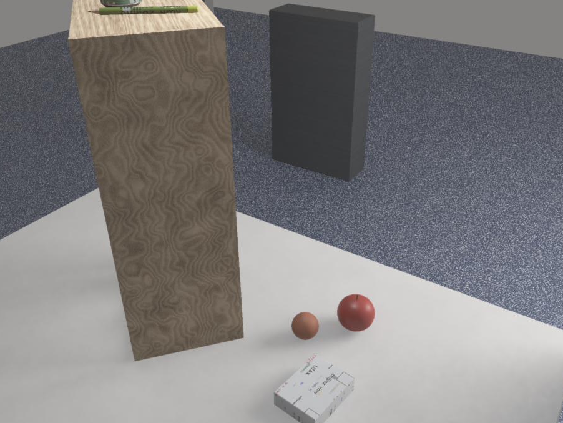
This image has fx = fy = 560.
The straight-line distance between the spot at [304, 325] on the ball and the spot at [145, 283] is 25 centimeters.
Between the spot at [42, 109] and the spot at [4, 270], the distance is 305 centimeters.
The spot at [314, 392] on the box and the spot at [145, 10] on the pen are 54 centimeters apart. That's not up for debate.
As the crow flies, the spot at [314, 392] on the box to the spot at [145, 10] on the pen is 54 centimeters.
